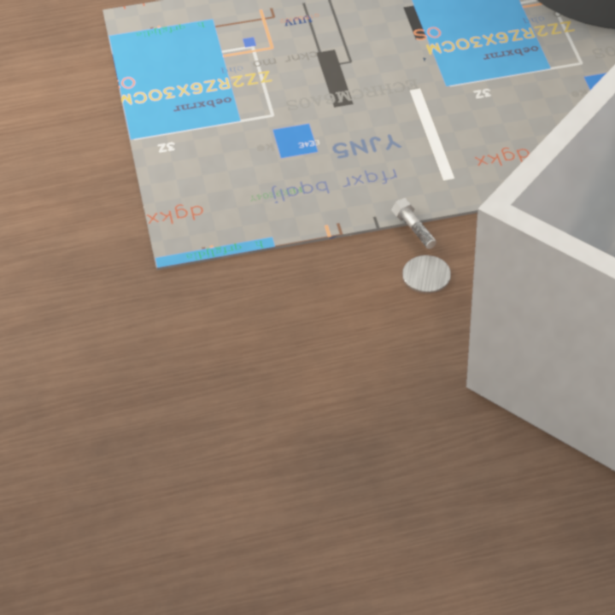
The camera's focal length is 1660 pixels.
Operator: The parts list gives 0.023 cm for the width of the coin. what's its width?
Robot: About 0.023m, going by the photo. Is 0.023 cm a typo?
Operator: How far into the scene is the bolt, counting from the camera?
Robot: About 0.833m.
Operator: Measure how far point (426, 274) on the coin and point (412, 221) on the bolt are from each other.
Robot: About 0.031m.
